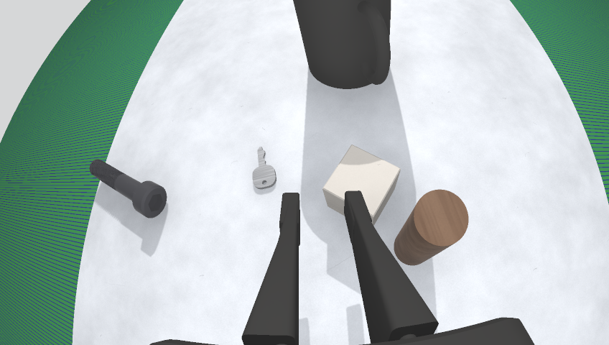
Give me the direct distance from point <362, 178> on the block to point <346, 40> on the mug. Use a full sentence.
Going straight from point <362, 178> on the block to point <346, 40> on the mug covers 0.111 meters.

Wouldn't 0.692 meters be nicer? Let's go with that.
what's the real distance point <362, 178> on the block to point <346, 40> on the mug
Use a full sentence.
Point <362, 178> on the block and point <346, 40> on the mug are 0.111 meters apart.

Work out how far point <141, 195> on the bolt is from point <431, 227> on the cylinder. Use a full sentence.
As the crow flies, point <141, 195> on the bolt to point <431, 227> on the cylinder is 0.216 meters.

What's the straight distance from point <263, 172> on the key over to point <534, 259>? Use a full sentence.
Between point <263, 172> on the key and point <534, 259>, the distance is 0.233 meters.

